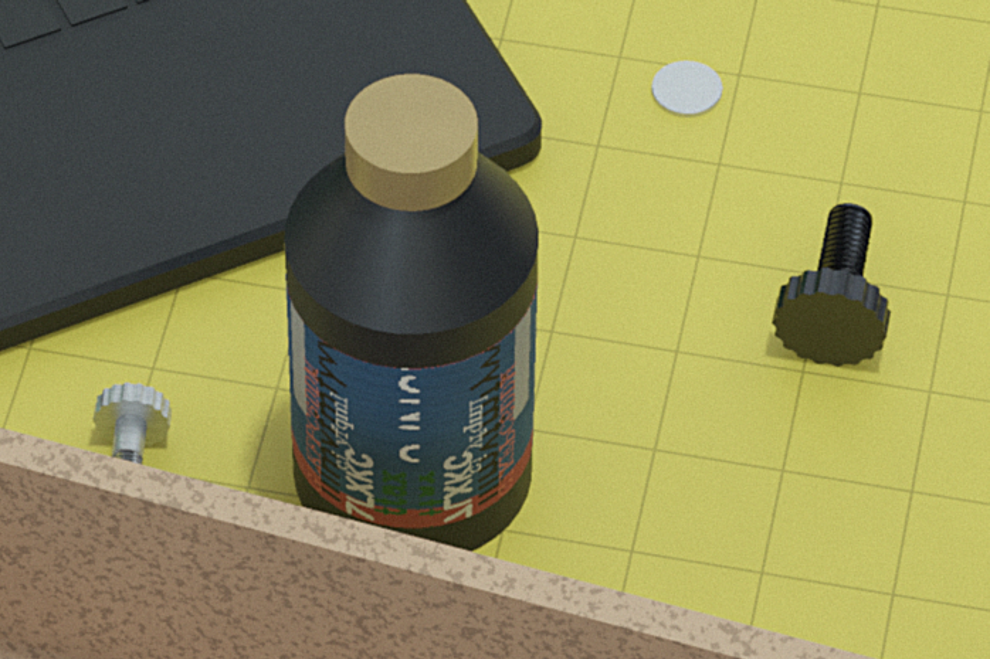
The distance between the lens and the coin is 1.234 m.
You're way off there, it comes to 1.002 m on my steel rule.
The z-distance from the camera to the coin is 1.002 m.
